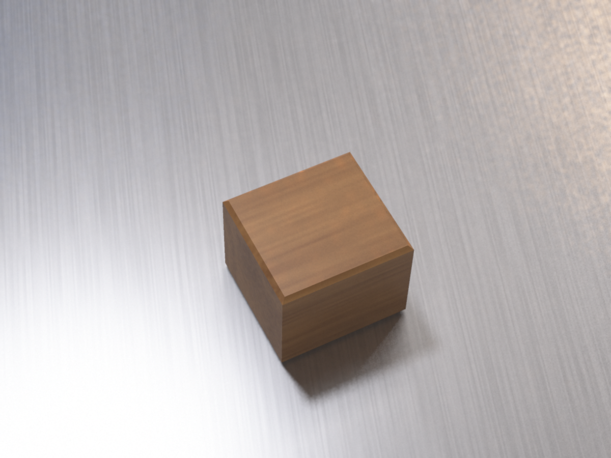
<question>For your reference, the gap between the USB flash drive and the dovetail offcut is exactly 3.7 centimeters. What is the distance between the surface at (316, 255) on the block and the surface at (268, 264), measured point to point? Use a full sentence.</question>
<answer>Measured in 3D, the distance from the surface at (316, 255) on the block to the surface at (268, 264) is 1.4 centimeters.</answer>
